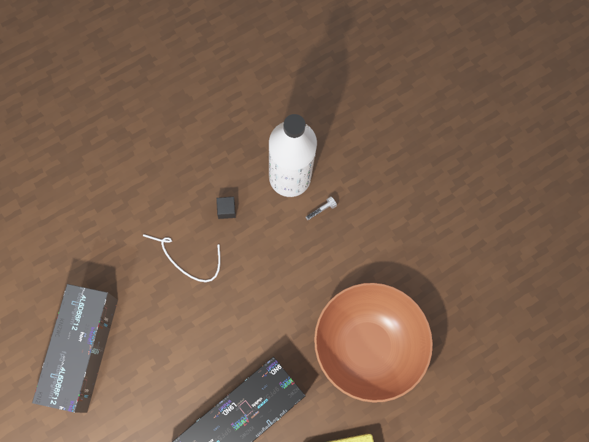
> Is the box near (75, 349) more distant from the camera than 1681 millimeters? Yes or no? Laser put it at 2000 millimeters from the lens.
Yes
